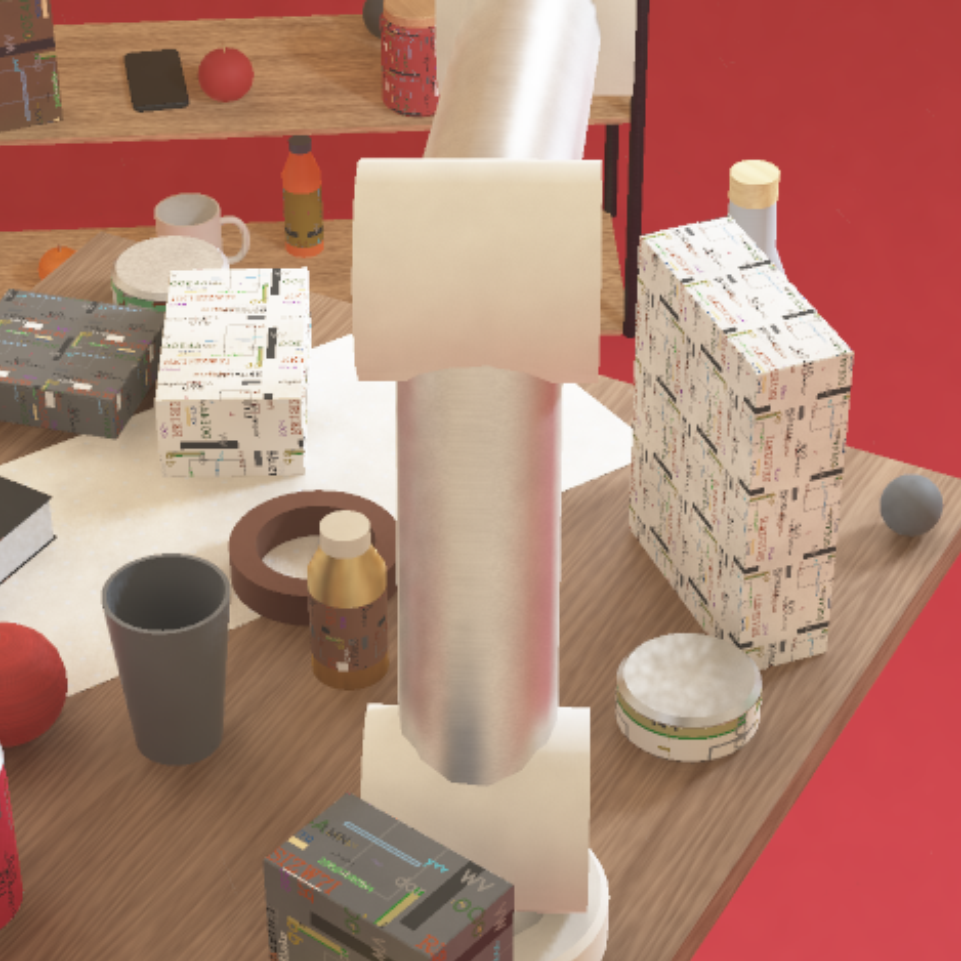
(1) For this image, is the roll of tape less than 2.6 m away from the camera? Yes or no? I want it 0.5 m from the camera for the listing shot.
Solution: Yes.
